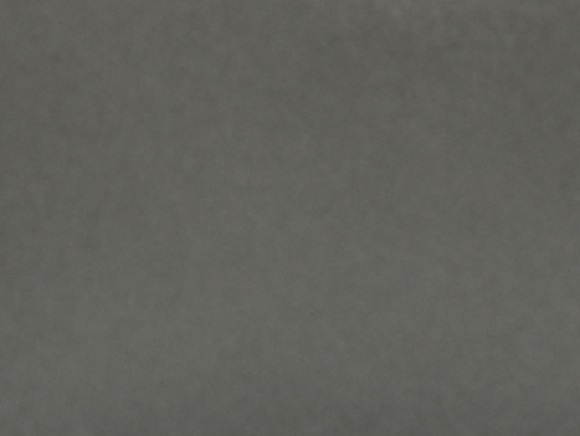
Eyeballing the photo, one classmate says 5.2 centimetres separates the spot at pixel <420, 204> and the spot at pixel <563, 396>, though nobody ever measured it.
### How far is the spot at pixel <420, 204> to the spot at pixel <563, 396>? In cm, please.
4 cm

